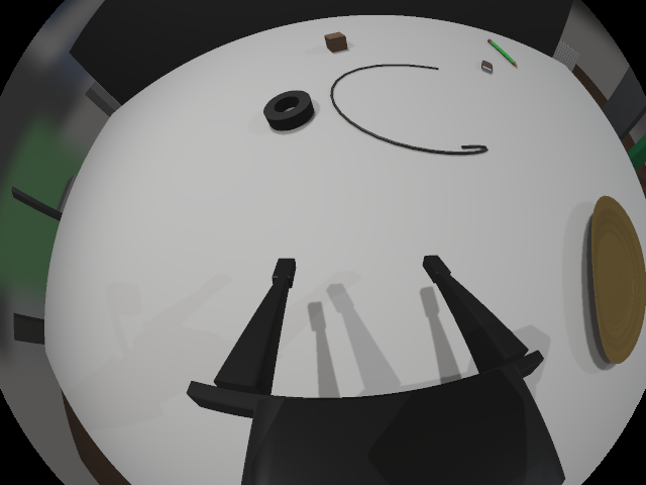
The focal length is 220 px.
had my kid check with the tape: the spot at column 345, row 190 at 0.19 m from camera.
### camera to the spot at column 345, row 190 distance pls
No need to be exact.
0.19 m

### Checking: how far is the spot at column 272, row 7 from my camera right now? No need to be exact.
0.36 m

